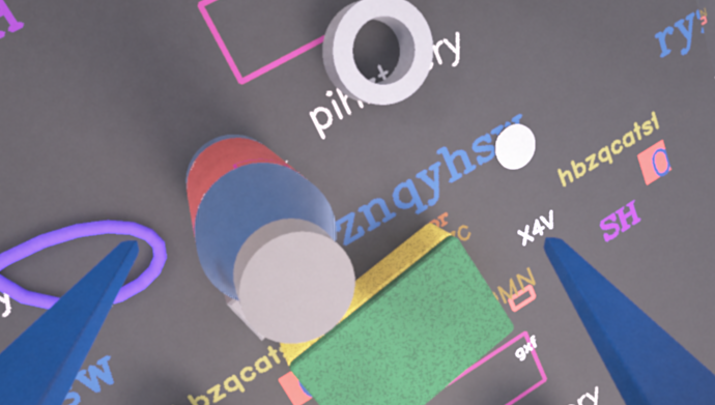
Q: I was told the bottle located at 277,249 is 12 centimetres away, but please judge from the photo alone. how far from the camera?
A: 14 centimetres
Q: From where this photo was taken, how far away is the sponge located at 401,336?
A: 29 centimetres
